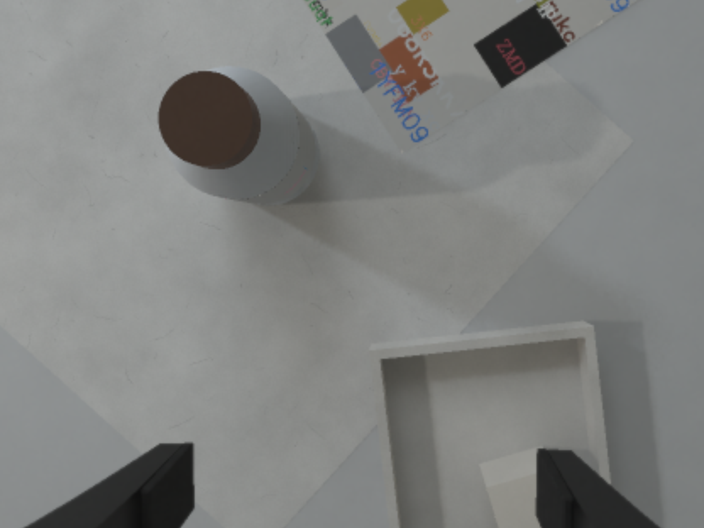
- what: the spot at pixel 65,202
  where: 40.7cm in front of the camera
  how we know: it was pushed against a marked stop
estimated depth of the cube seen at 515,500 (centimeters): 35.3
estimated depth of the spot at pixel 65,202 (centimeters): 40.7
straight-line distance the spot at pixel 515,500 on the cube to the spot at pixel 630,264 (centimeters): 14.2
